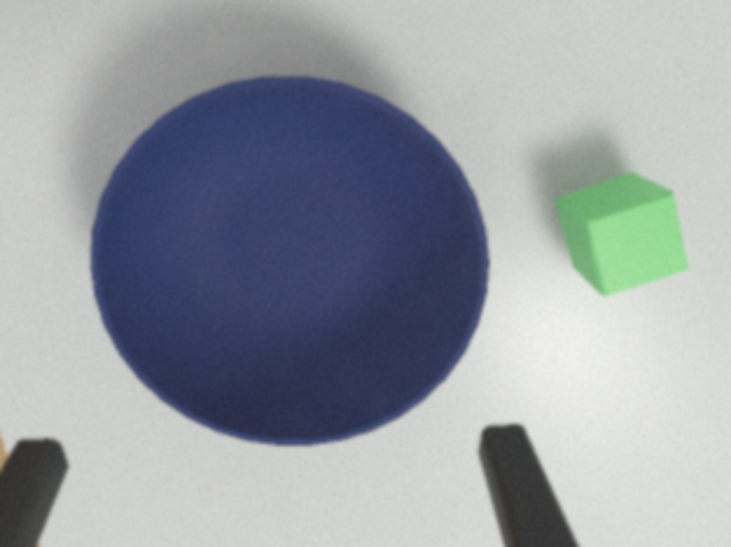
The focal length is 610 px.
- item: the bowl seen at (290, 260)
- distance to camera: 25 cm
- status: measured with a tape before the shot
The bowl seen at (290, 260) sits 25 cm from the camera.
